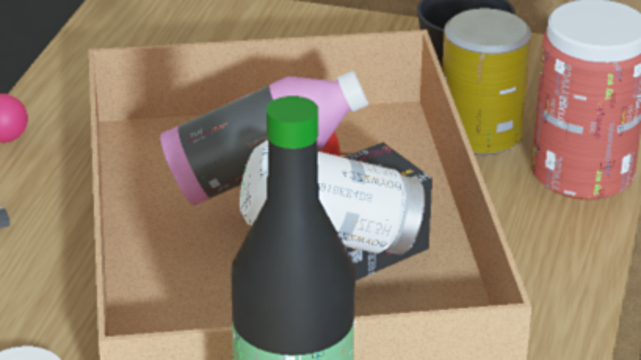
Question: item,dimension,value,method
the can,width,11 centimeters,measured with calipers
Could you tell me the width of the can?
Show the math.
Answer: Actual size ~ 11.0 cm (from the question)
No estimate is needed, so the answer is 11.0 cm.
